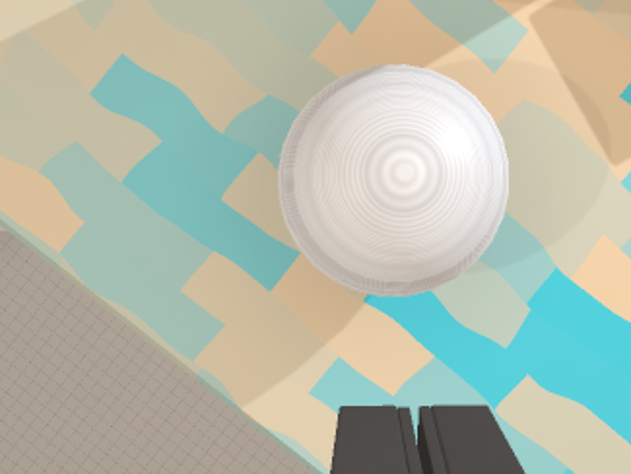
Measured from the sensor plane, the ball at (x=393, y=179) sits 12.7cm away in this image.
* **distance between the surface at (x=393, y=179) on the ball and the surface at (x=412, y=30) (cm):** 5.6
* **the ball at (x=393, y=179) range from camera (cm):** 12.7
